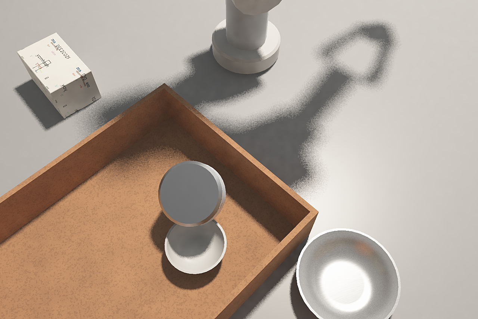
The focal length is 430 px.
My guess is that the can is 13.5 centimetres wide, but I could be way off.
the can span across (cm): 8.7
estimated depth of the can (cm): 55.1
